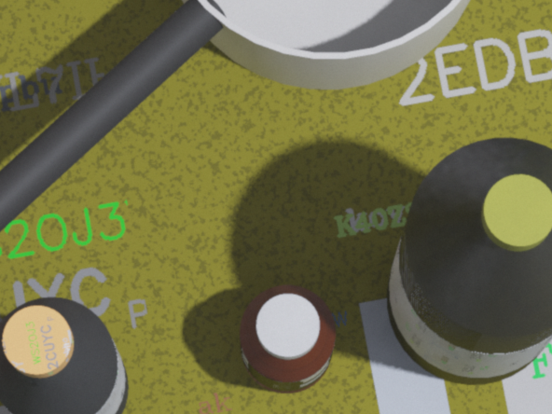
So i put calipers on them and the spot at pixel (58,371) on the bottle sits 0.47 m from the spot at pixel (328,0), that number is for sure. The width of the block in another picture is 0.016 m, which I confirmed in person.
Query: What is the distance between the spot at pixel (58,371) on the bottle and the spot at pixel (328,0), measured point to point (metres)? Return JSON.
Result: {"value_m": 0.47}
